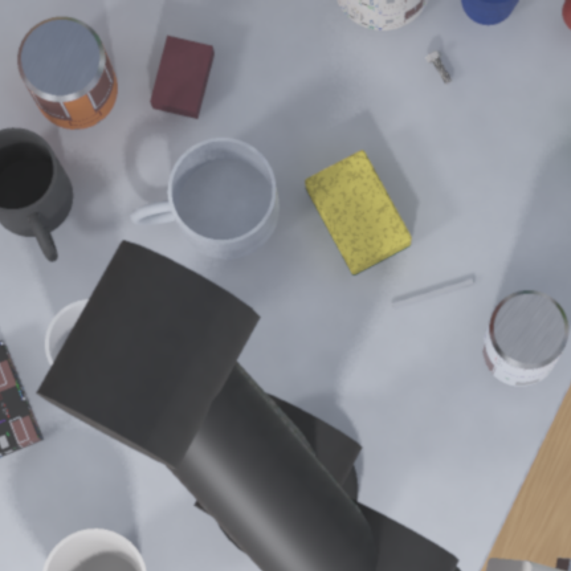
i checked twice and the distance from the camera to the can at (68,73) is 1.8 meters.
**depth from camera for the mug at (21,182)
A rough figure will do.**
1.9 meters

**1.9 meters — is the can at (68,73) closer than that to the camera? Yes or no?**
yes

